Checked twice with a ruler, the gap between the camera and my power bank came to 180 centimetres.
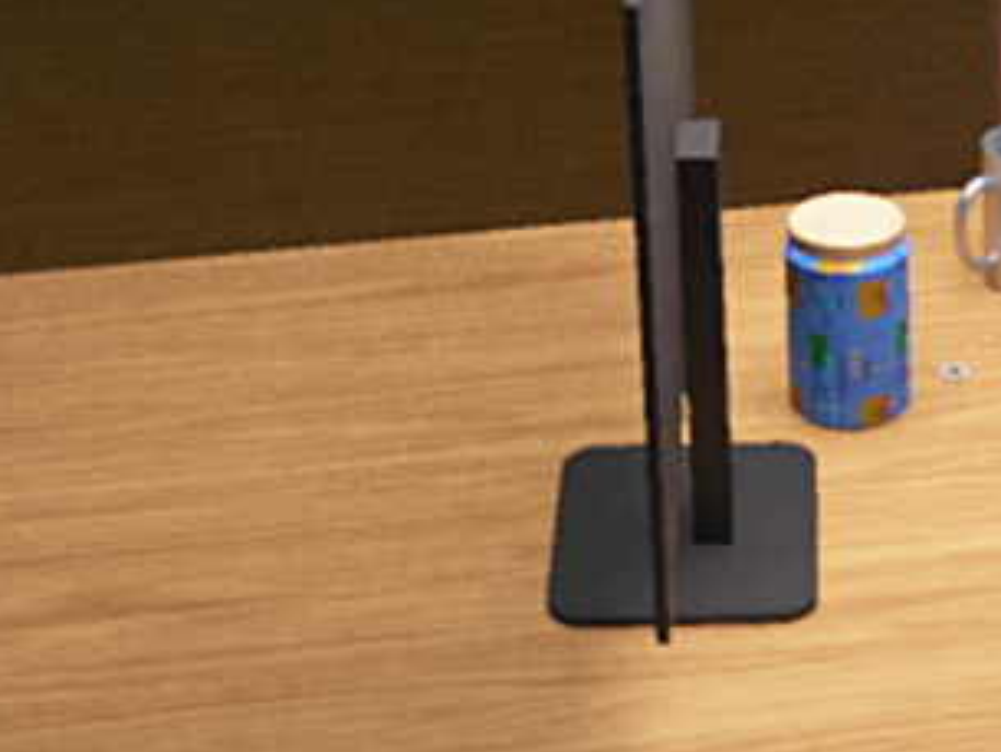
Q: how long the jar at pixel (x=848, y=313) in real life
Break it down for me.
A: Distance from the camera ~ 236.3 cm
Opposite edges: (844, 195), (850, 428)
Size in the image = sqrt((850 - 844)**2 + (428 - 195)**2) = 233 px
Focal length ~ 3510 px
True size = distance from the camera * size in the image / focal length = 236.3 * 233 / 3510 = 15.7 cm
